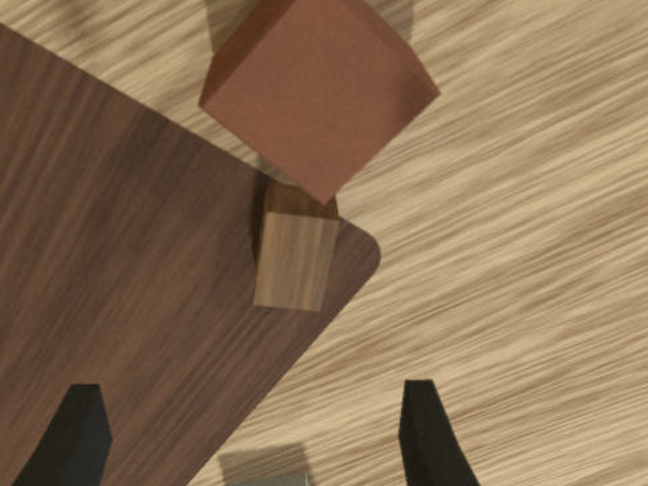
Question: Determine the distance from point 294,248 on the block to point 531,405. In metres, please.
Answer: 0.138 m

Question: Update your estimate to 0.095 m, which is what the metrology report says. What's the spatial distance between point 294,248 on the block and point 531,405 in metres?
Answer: 0.095 m

